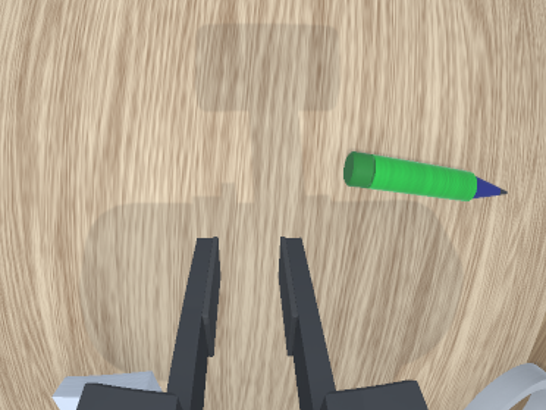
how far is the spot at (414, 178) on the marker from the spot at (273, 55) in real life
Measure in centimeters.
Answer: 7.7 centimeters.
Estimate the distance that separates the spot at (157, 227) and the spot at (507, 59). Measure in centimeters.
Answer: 19.6 centimeters.
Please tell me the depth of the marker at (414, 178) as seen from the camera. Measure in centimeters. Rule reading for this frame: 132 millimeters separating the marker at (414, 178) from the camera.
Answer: 13.2 centimeters.
